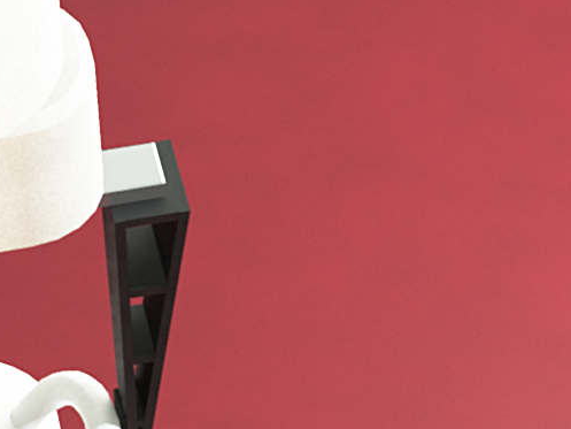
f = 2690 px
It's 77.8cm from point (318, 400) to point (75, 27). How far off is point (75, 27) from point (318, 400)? 77.8cm.
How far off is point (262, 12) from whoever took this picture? Approx. 189.4cm.
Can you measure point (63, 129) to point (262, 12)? Approx. 110.6cm.
